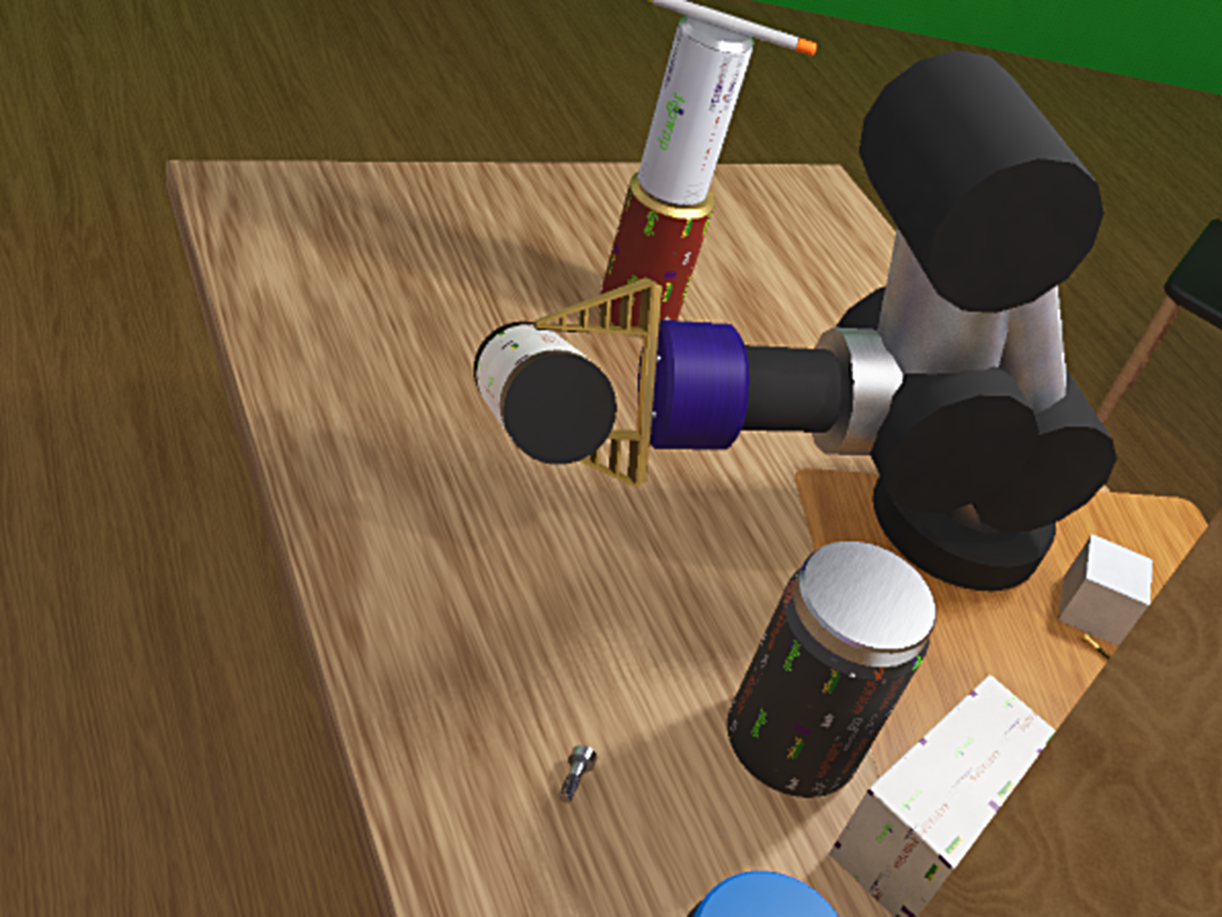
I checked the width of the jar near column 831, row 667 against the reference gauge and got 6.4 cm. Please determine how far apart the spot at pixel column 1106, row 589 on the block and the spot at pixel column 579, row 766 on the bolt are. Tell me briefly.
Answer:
31.4 cm
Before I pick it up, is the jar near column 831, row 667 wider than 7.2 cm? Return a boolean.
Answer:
false
